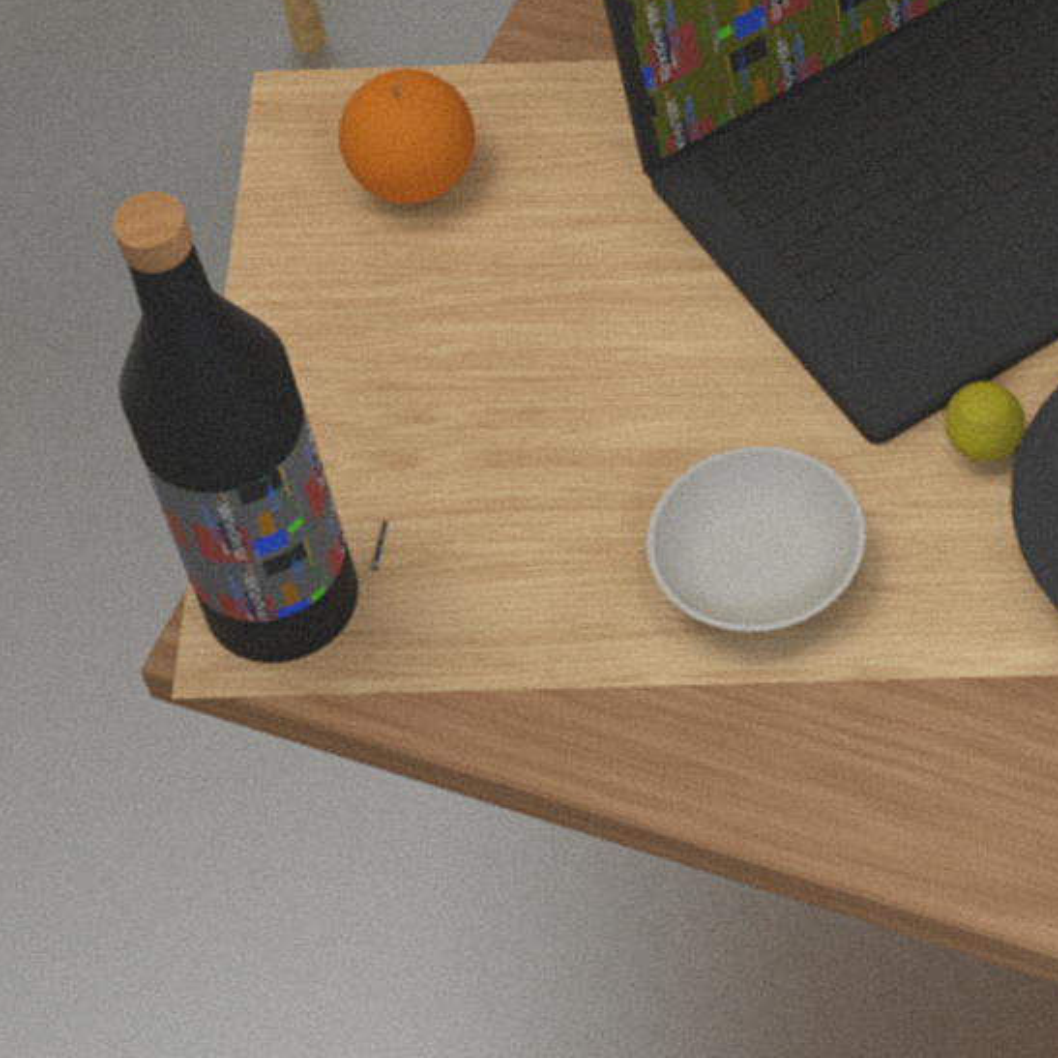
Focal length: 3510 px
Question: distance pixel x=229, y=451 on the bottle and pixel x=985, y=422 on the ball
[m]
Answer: 0.38 m.

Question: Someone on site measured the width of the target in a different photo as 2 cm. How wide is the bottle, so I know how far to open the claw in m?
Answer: 0.07 m.

